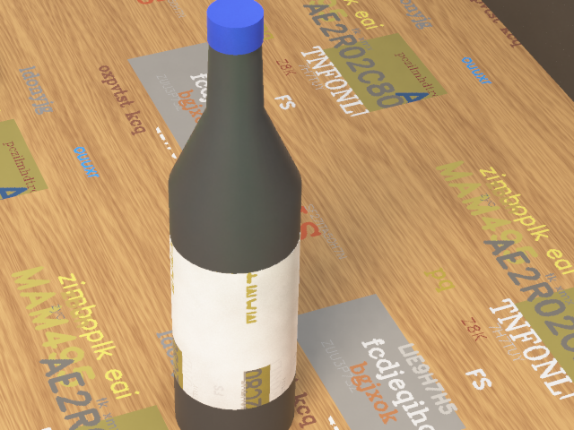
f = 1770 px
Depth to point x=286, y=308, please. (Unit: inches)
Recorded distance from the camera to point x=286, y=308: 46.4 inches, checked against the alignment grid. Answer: 46.4 inches
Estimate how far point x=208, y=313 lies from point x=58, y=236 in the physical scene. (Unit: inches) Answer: 11.6 inches
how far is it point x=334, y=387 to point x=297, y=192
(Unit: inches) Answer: 8.6 inches
